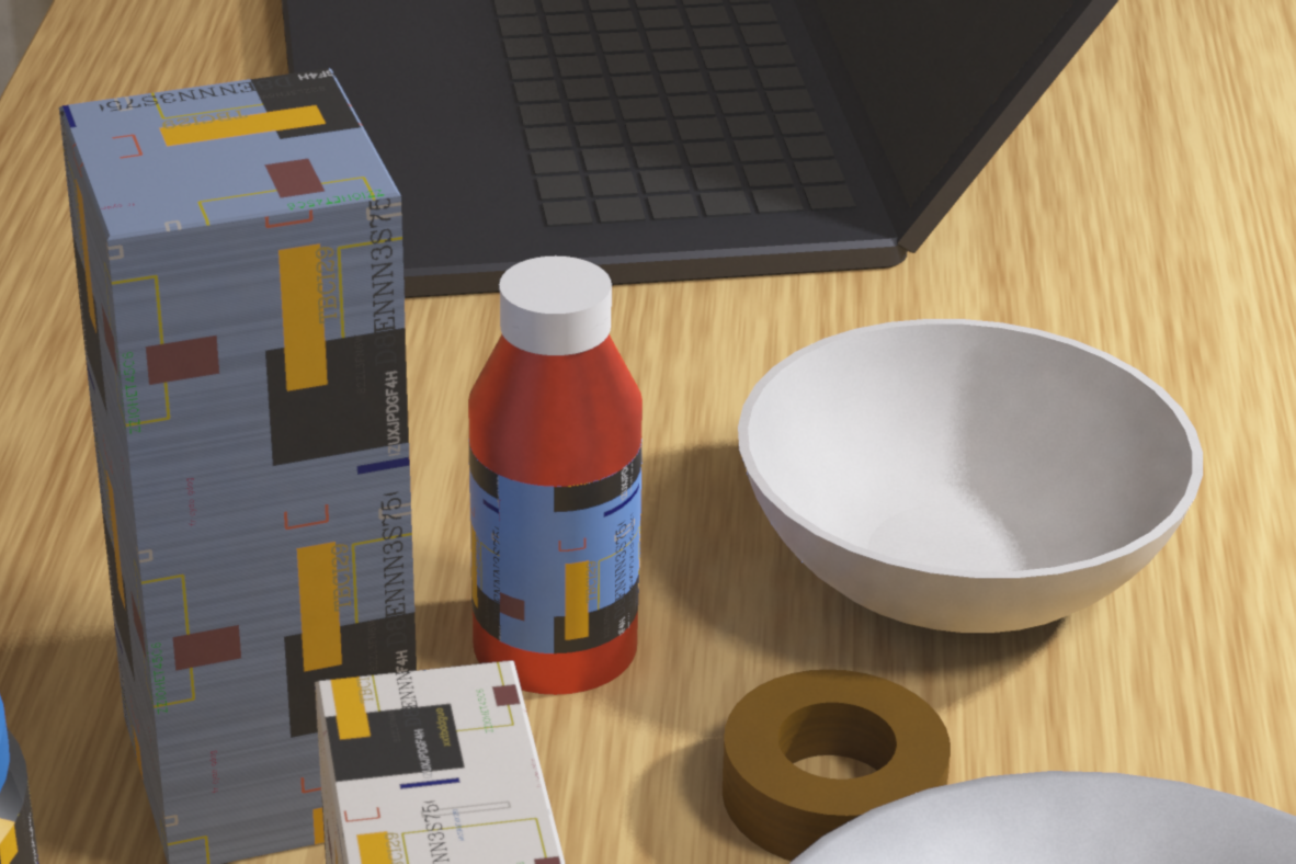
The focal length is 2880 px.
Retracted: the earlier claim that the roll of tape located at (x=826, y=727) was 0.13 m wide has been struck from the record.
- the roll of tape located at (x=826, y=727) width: 0.063 m
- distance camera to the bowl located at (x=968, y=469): 0.899 m
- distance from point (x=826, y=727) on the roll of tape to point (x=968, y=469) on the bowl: 0.139 m
